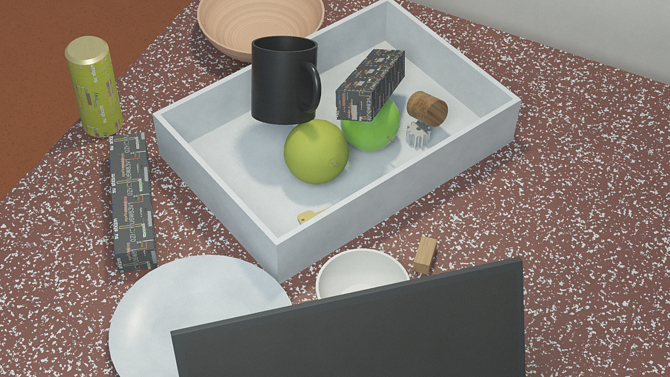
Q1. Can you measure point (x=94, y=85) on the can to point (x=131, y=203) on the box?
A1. Straight line: 164 mm.

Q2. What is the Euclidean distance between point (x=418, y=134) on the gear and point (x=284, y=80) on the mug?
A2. Just about 204 mm.

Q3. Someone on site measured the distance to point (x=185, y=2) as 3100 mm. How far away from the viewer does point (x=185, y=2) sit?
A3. That's 3100 mm.

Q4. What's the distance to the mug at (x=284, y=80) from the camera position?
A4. That's 1334 mm.

